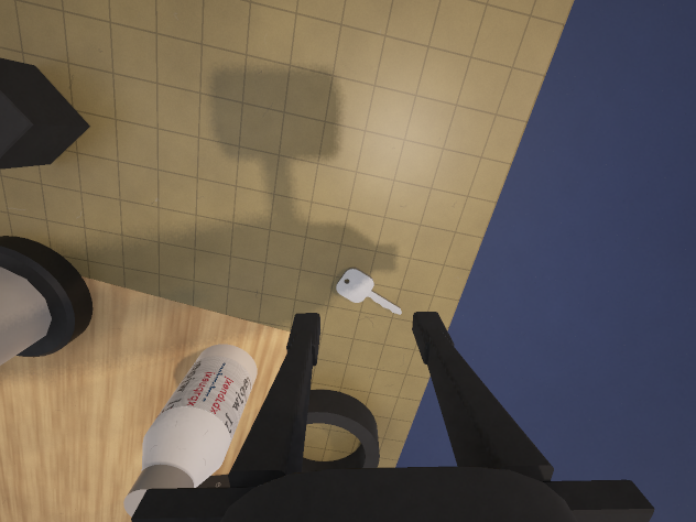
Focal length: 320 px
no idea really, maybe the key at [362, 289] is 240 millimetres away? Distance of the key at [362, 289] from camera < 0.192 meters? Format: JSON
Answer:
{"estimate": false}
